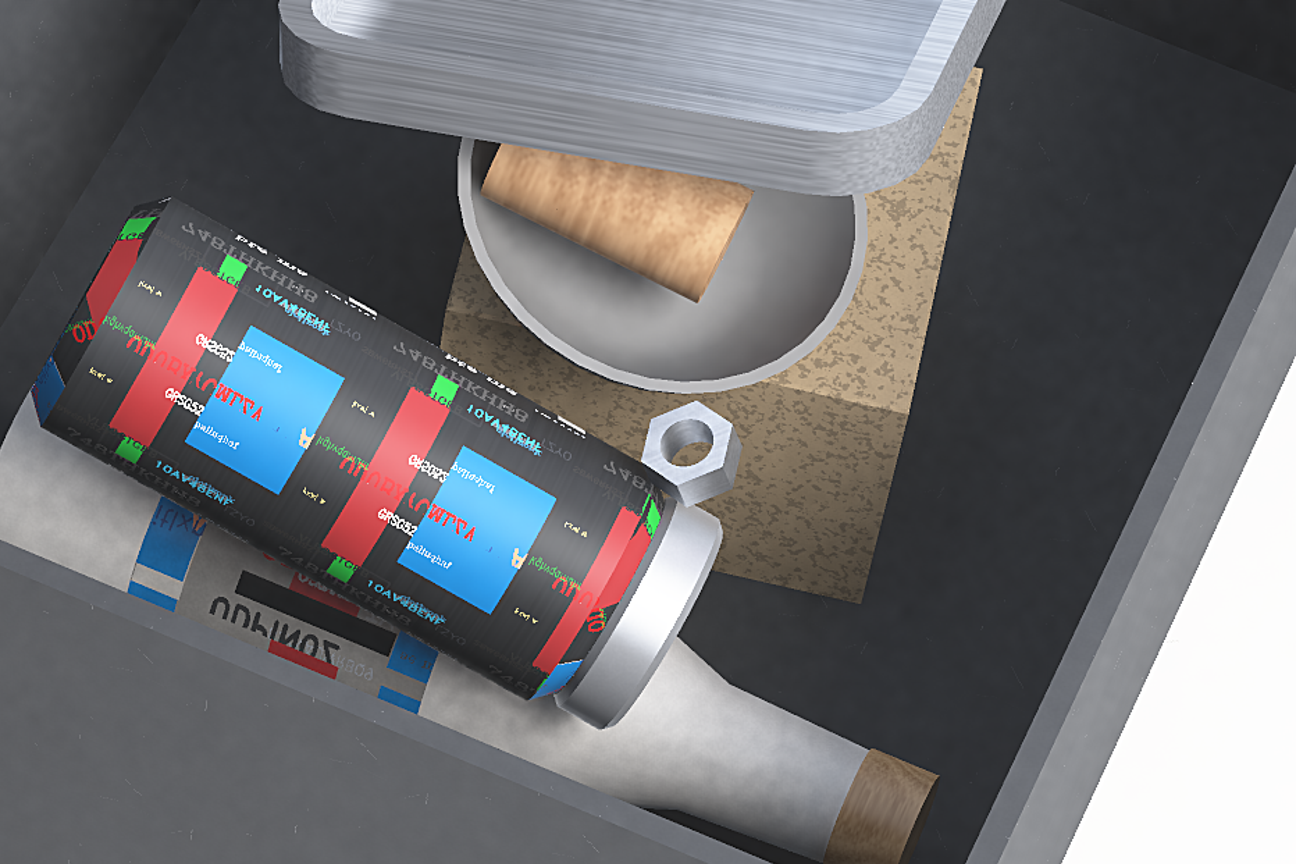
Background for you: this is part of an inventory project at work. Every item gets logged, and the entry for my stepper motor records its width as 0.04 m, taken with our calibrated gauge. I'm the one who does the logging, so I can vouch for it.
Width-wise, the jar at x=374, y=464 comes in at 0.06 m.
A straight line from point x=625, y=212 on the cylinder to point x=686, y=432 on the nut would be 0.06 m long.
